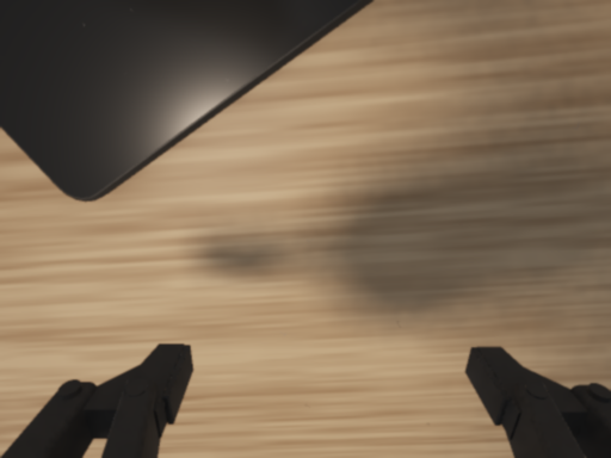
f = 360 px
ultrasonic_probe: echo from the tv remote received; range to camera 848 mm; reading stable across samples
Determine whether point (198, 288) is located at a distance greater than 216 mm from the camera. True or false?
False.
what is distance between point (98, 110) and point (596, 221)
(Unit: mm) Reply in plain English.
A straight line from point (98, 110) to point (596, 221) would be 173 mm long.
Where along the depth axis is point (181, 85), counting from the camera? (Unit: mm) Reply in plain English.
The distance between the lens and point (181, 85) is 106 mm.
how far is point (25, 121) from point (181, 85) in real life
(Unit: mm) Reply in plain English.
Measured point to point, point (181, 85) and point (25, 121) are 51 mm apart.
